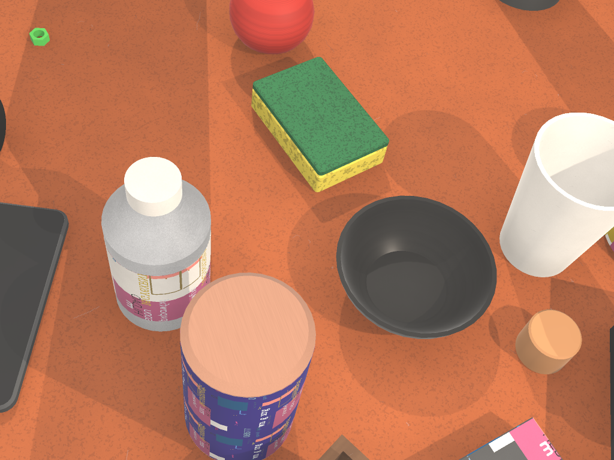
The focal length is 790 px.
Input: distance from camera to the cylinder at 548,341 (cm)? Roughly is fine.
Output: 50
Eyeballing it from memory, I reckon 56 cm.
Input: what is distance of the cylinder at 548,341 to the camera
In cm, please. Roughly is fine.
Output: 50
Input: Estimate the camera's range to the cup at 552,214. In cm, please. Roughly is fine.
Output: 49
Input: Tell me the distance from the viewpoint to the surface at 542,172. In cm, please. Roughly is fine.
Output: 48
